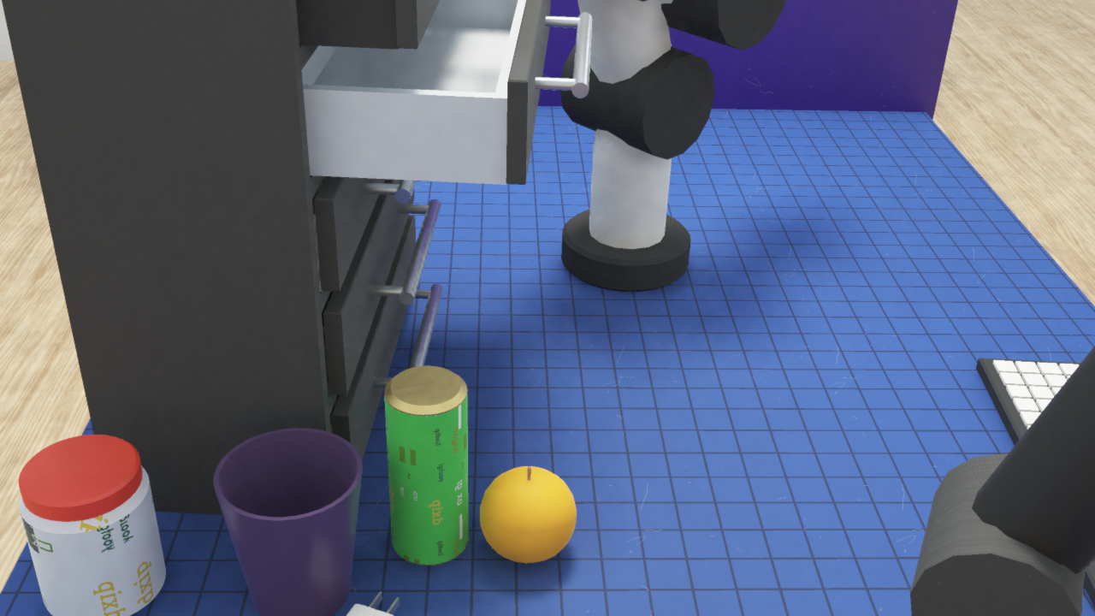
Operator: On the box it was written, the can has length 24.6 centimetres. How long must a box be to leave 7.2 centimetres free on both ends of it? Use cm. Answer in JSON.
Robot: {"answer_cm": 39}
